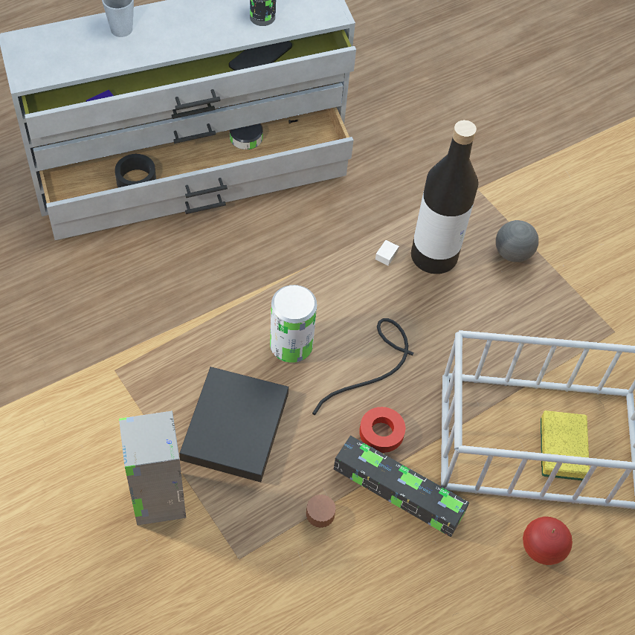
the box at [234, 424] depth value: 1.6 meters
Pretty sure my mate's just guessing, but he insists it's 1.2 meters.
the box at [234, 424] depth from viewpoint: 1.6 meters
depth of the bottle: 1.6 meters
